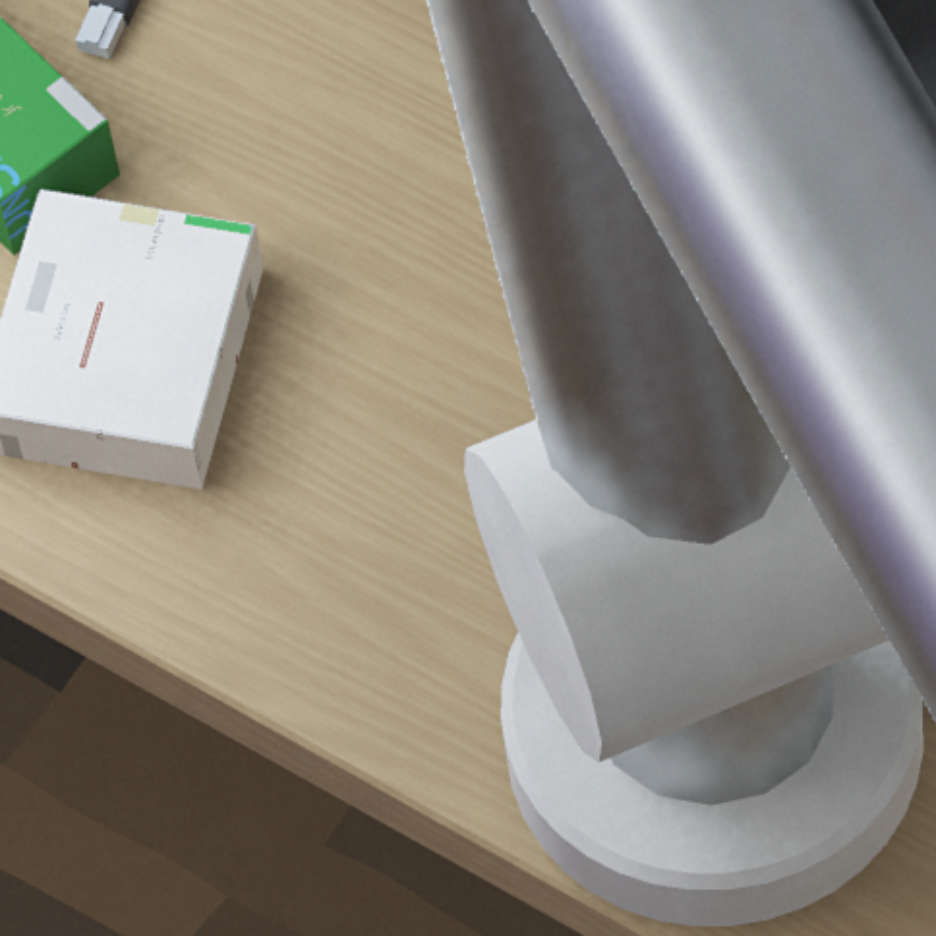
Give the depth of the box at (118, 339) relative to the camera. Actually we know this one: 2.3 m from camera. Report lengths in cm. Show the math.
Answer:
Depth ≈ 230.0 cm (your figure)
There's nothing to calculate: the depth is 230.0 cm.
